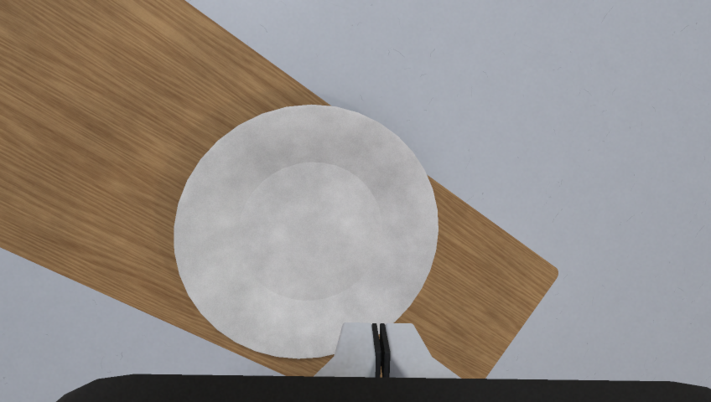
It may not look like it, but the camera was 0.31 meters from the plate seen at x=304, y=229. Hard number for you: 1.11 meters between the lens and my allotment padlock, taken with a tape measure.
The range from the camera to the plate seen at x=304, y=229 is 0.31 meters.
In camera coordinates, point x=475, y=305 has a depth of 0.37 meters.
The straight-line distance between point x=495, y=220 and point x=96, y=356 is 0.34 meters.
